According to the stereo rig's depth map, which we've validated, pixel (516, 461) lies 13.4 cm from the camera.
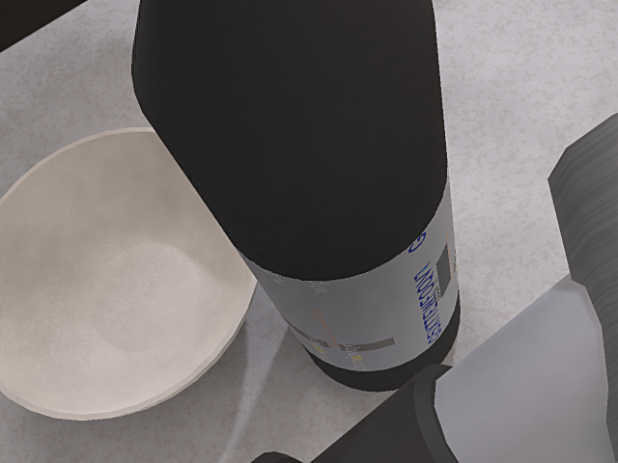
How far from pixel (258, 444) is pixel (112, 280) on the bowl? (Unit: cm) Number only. 9.6
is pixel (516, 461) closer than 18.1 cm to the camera Yes
